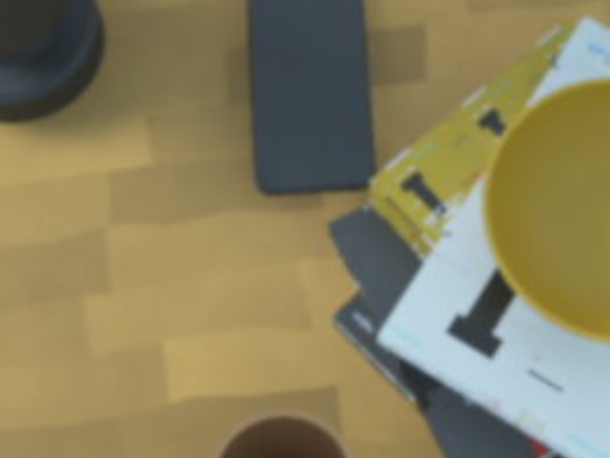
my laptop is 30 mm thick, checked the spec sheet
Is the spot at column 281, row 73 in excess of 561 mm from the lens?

Yes.

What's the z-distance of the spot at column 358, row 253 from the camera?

786 mm.

